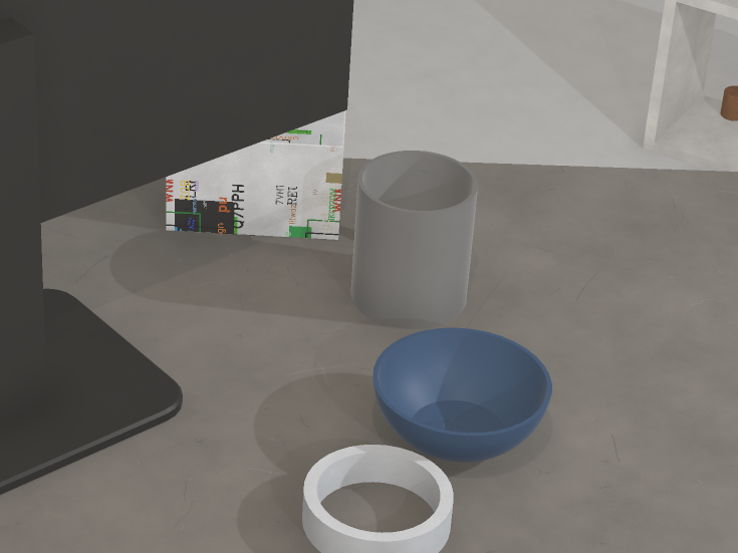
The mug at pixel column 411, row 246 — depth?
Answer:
The depth is 1.44 metres.
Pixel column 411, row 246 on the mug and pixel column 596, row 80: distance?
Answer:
They're about 1.8 metres apart.
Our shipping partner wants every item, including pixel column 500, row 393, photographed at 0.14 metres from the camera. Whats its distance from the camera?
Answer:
I'd estimate 1.4 metres.
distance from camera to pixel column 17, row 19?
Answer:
Around 1.24 metres.
